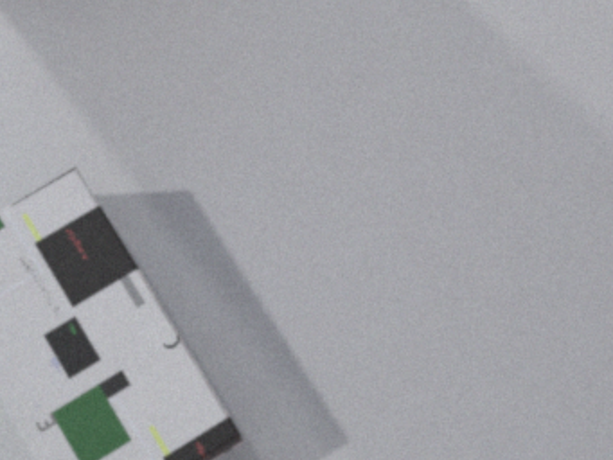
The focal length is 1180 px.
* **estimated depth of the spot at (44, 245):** 27.6 cm
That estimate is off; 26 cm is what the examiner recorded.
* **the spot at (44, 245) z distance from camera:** 26 cm
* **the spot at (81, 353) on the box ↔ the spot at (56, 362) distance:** 0.6 cm
